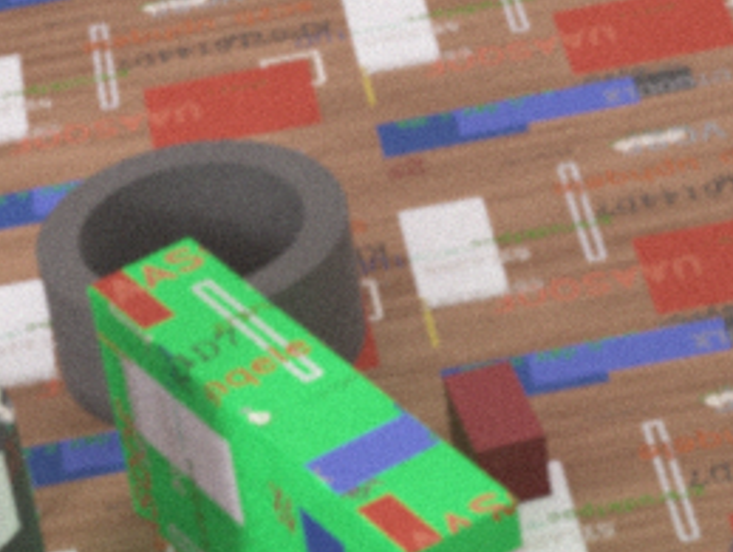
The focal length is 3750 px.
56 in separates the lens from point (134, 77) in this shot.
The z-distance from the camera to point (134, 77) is 56 in.
